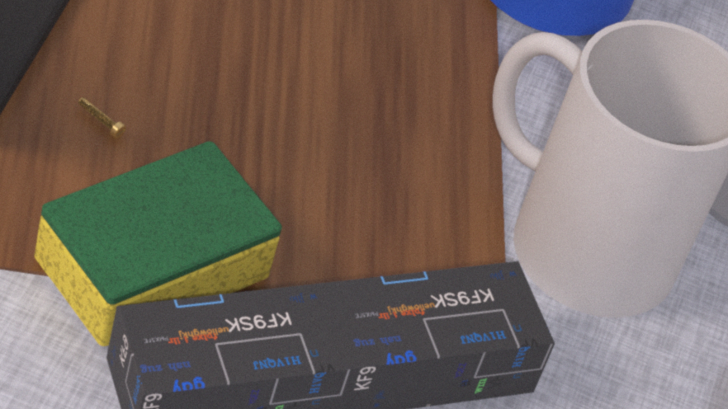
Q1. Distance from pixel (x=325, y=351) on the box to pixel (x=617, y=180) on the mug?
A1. 14.4 cm

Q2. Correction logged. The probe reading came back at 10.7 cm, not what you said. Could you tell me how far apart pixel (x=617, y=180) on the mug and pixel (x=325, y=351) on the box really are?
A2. 10.7 cm

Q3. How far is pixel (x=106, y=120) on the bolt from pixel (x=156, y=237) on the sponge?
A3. 7.3 cm

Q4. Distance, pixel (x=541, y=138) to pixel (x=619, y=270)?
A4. 8.3 cm

